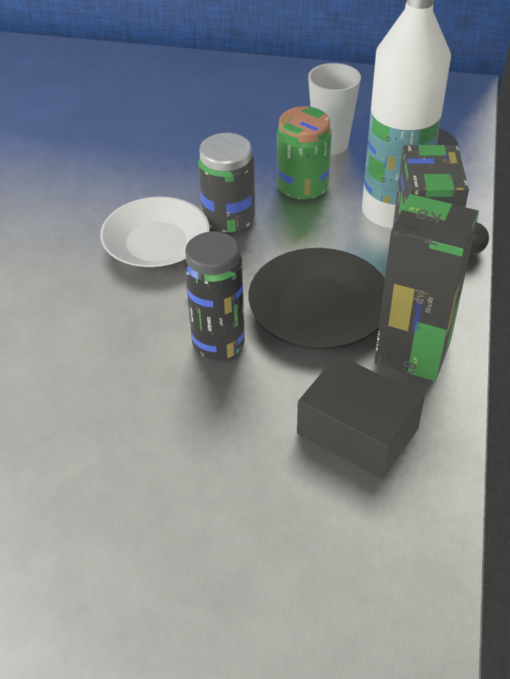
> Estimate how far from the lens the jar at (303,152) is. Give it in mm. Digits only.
1165
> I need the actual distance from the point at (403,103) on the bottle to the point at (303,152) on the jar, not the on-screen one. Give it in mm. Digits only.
168
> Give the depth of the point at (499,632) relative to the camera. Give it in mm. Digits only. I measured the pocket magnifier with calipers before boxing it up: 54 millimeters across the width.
1541
